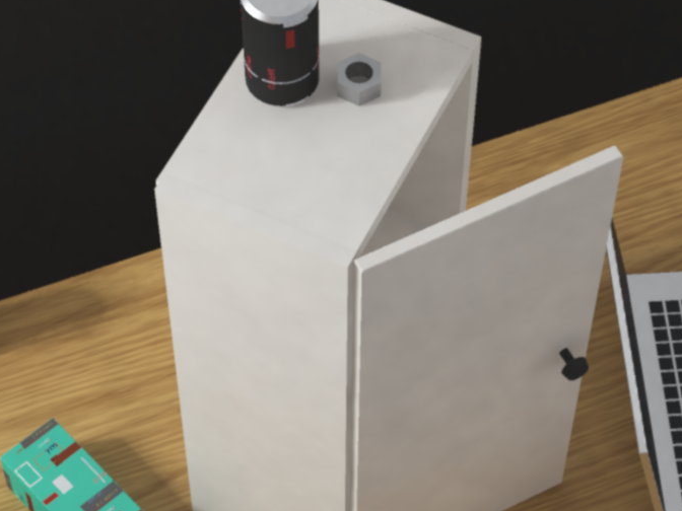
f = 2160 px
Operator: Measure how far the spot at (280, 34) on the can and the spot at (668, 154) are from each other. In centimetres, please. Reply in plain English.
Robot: My estimate is 93 centimeters.
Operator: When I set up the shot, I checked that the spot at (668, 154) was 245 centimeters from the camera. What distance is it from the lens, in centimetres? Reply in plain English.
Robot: It's 245 centimeters away.
